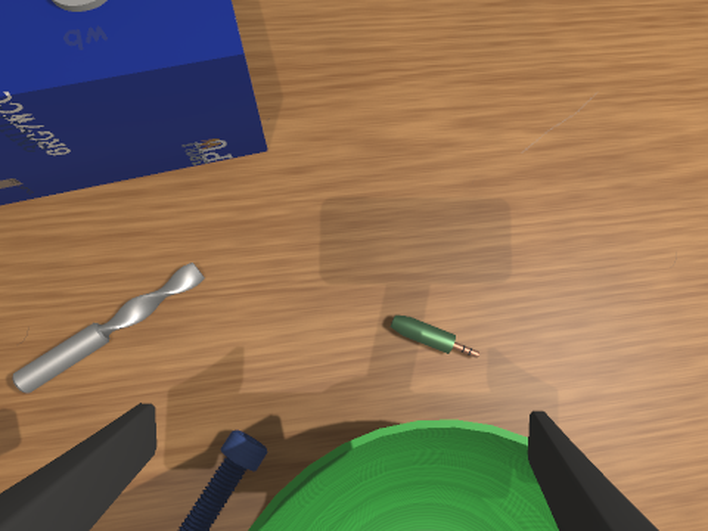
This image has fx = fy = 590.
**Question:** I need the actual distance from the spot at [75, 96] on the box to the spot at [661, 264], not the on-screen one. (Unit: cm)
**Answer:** 28.2 centimeters

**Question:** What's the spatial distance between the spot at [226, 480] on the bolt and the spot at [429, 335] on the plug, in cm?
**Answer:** 11.1 centimeters

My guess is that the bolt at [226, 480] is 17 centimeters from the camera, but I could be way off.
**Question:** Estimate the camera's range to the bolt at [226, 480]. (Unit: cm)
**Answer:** 26 centimeters

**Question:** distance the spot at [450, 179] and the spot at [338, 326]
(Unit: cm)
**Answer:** 9.7 centimeters

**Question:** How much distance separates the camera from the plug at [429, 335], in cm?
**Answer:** 28 centimeters

